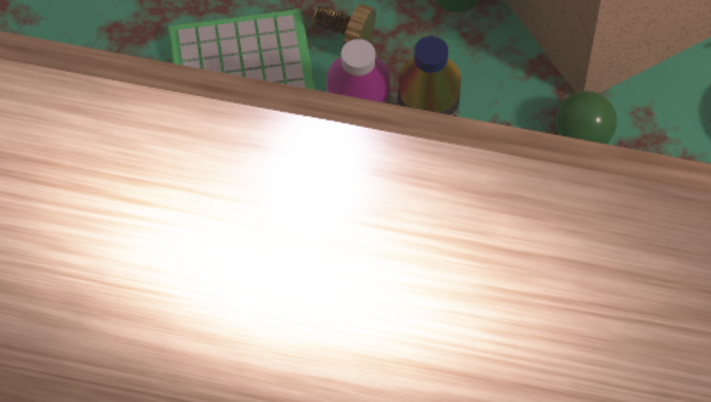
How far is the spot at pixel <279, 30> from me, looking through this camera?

About 1.81 m.

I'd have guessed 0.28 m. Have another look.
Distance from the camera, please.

About 1.81 m.

